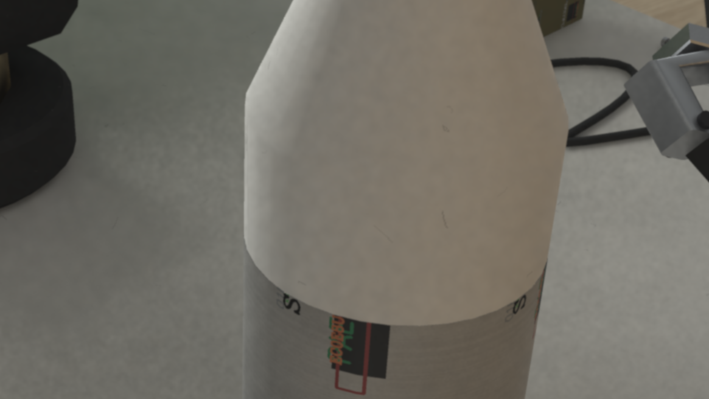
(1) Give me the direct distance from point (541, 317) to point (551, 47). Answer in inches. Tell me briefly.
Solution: In the real scene, point (541, 317) and point (551, 47) are separated by 11in, point to point.
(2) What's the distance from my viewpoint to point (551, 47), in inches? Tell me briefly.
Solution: The distance between the lens and point (551, 47) is 30.5in.
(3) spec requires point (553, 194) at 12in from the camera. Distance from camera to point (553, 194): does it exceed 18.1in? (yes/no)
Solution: No
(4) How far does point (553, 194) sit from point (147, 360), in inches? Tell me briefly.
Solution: The direct distance between point (147, 360) and point (553, 194) works out to 10in.
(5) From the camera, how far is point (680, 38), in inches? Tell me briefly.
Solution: Point (680, 38) sits 12.6in from the camera.
